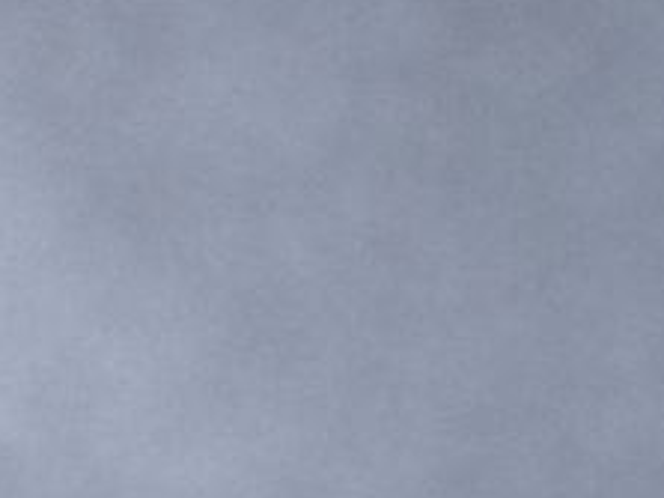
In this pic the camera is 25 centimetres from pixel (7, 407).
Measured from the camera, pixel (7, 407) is 25 centimetres away.
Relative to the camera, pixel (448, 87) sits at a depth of 22 centimetres.
